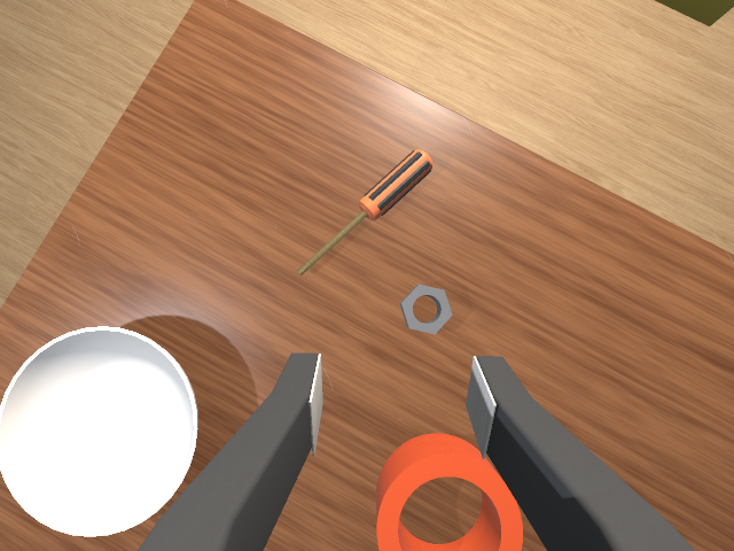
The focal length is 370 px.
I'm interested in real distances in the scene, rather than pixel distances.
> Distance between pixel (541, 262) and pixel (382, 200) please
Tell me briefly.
~0.156 metres
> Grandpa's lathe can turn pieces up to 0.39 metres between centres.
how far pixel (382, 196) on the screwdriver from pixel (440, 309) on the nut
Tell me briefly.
approx 0.109 metres
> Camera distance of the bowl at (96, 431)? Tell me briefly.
Depth: 0.325 metres.
